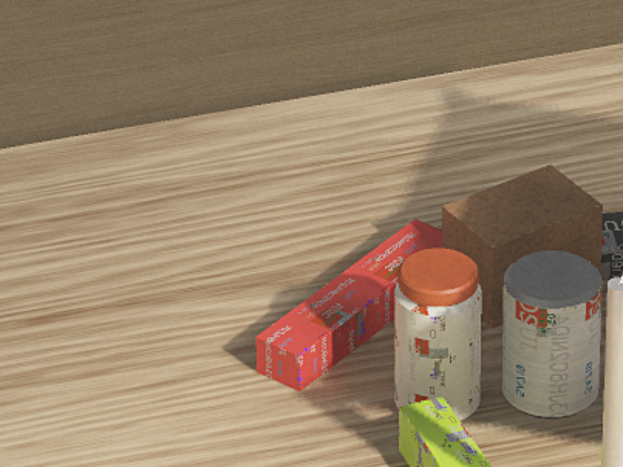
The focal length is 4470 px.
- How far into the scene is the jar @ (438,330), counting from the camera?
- around 3.33 m
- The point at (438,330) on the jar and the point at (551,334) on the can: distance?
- around 0.09 m
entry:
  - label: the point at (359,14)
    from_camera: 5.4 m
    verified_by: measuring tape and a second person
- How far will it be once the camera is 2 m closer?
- 3.4 m
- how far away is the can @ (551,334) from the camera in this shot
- around 3.33 m
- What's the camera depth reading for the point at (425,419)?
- around 3.31 m
